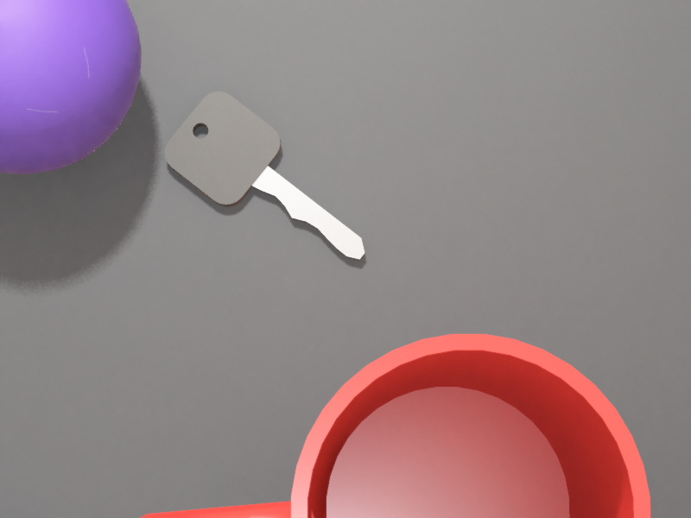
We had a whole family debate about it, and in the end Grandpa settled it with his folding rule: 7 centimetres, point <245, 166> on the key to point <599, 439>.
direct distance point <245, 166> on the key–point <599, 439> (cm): 7
